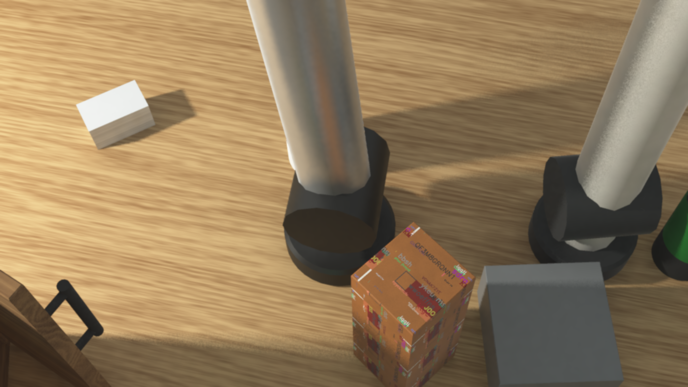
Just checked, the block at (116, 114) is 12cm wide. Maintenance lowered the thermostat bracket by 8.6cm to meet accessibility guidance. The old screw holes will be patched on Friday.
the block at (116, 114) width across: 12cm.
